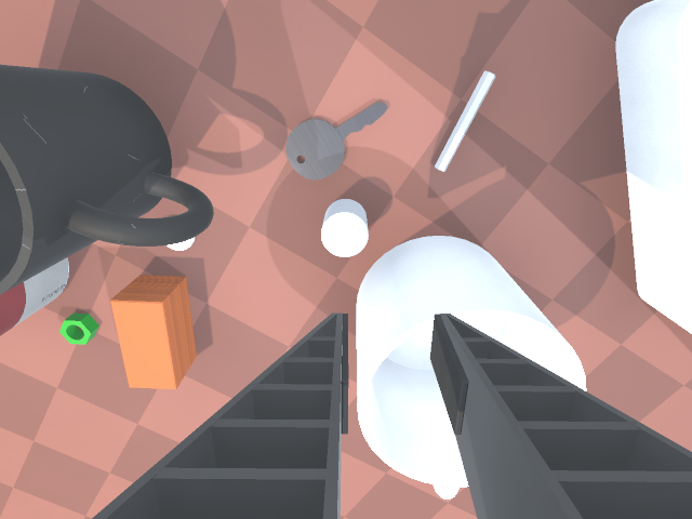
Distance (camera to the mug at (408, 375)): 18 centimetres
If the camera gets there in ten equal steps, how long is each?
That comes to 1.8 centimetres.
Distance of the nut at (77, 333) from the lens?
It's 18.2 centimetres away.
